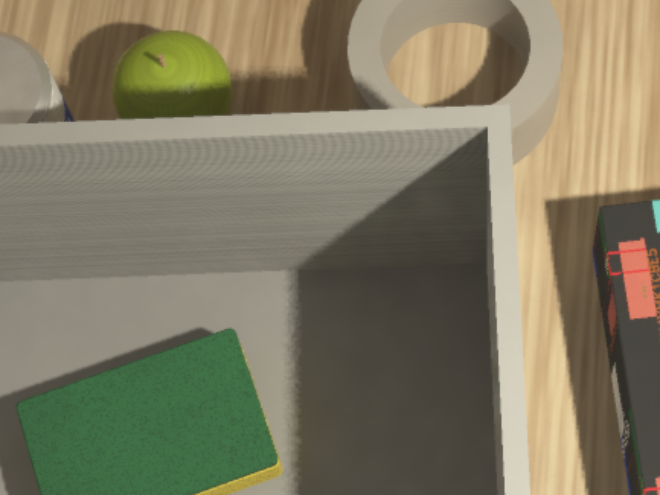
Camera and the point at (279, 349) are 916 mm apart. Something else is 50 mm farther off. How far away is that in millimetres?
966 mm.
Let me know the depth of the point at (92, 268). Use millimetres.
Approx. 924 mm.
